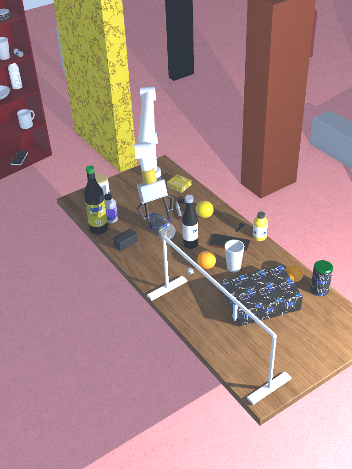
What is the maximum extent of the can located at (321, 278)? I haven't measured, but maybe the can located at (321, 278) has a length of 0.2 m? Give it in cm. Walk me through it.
Distance from the camera ≈ 224.7 cm
Opposite edges: (318, 295), (324, 260)
Size in pixels = √((324 − 318)² + (295 − 260)²) = 36 px
Focal length ≈ 640 px
Real size = distance from the camera × size in pixels ÷ focal length = 224.7 × 36 ÷ 640 = 12.6 cm
